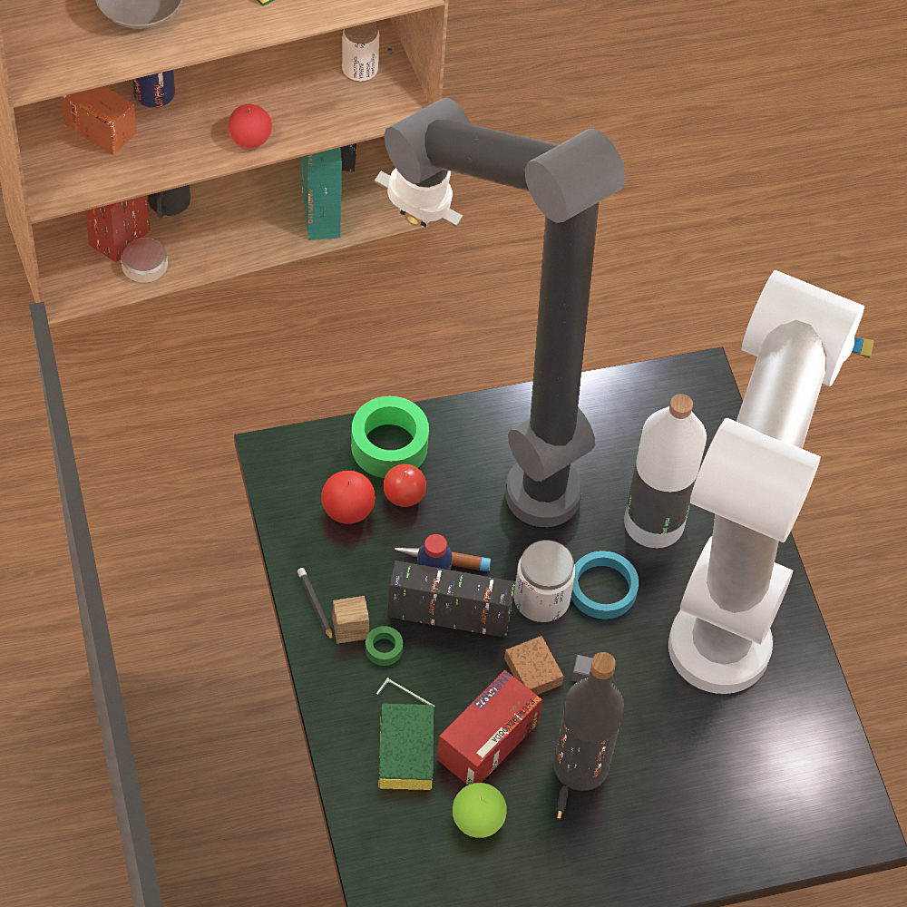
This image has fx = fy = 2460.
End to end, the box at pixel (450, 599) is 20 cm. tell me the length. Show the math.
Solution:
Real span = 20.0 cm (given)
So the length is 20.0 cm.
